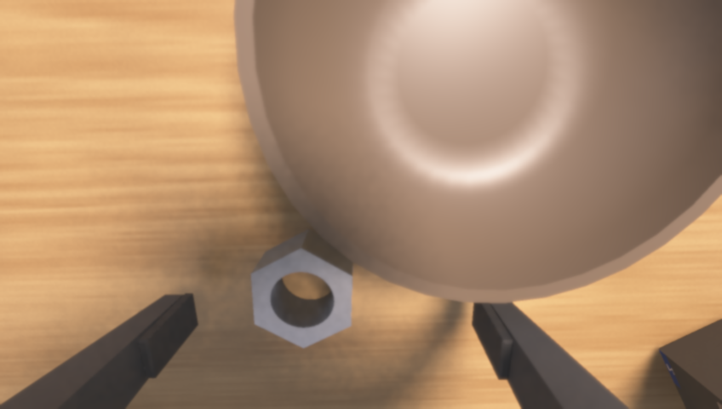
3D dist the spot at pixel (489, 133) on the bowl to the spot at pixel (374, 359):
8 cm.
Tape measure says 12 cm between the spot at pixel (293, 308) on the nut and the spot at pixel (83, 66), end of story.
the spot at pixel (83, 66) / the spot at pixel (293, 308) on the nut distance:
12 cm.
